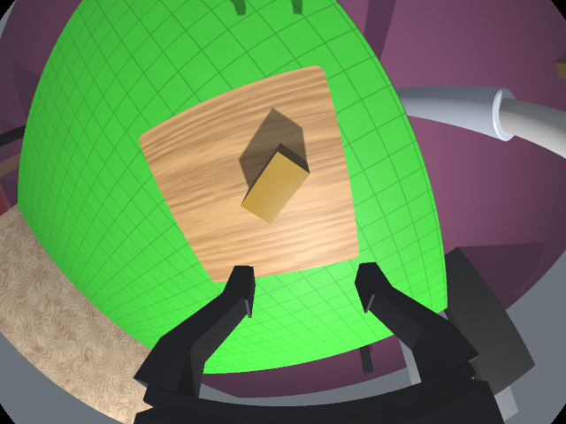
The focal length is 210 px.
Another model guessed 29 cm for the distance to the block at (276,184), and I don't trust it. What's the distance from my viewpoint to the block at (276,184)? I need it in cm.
22.8

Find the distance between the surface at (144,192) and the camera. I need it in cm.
29.7

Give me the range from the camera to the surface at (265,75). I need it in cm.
21.6

